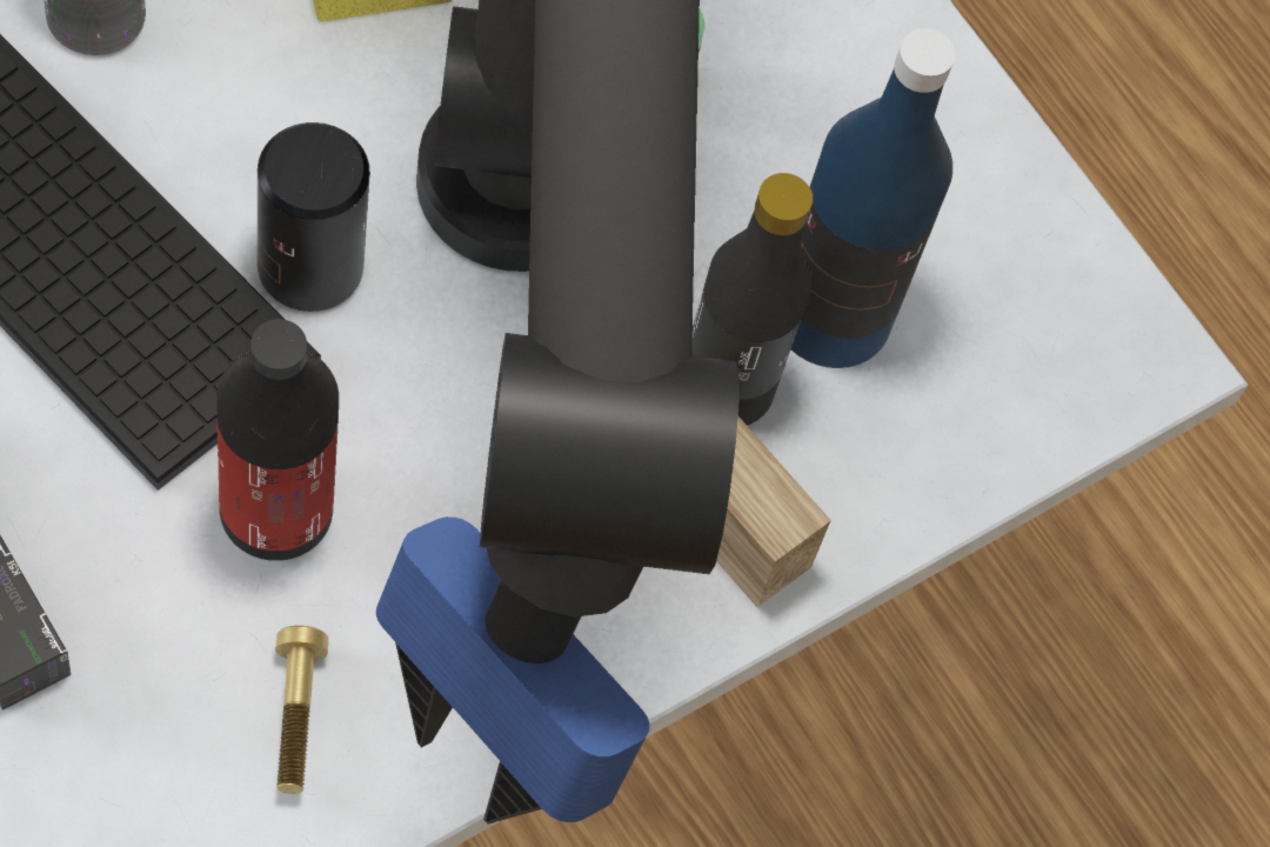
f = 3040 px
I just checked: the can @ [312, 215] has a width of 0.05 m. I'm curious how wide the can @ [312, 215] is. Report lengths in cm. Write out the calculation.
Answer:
True span ≈ 5.0 cm (given)
Answer: 5.0 cm
